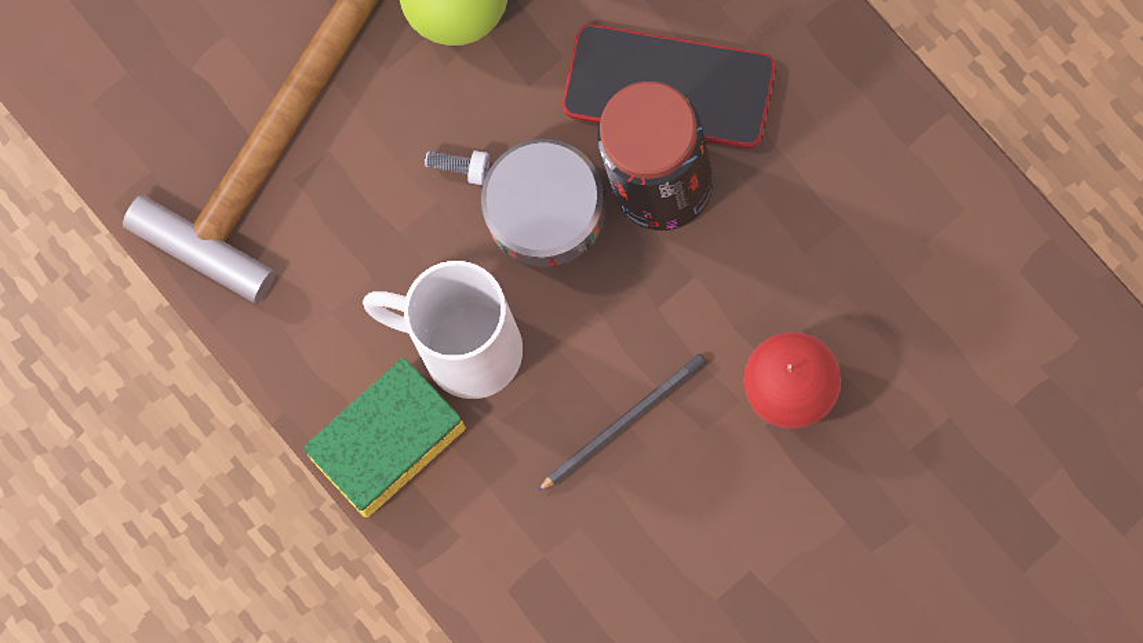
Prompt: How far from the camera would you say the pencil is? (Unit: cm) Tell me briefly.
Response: I'd estimate 323cm.

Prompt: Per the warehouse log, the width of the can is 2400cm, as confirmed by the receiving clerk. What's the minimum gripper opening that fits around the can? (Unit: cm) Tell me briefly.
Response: Roughly 8cm. The 2400cm figure must have the wrong number or unit.

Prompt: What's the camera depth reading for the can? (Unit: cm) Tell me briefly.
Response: Maybe 324cm.

